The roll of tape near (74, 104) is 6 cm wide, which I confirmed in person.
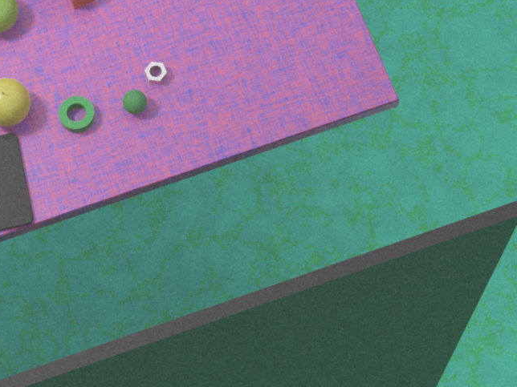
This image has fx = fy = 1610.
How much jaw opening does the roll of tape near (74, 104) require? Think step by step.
True size = 6.0 cm (as stated)
Answer: 6.0 cm
